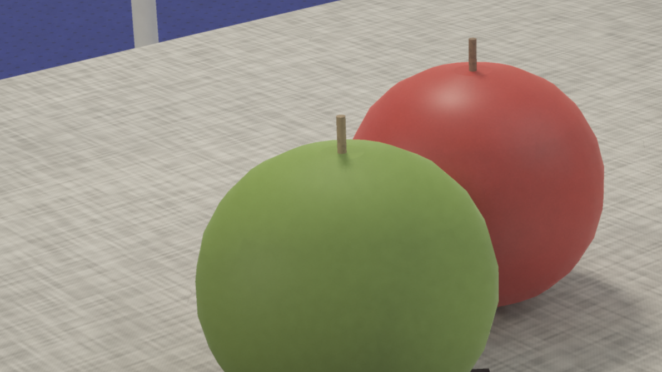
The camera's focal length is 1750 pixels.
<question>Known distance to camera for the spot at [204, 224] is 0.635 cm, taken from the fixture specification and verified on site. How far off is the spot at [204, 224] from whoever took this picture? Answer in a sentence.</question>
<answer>It looks closer to 0.635 metres, so I'd double-check that 0.635 cm.</answer>
